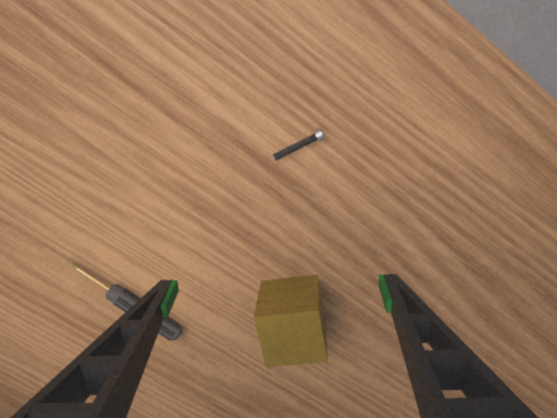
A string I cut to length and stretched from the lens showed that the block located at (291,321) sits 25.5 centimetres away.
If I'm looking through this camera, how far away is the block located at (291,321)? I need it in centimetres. 25.5 centimetres
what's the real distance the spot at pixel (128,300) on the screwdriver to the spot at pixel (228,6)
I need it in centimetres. 19.5 centimetres
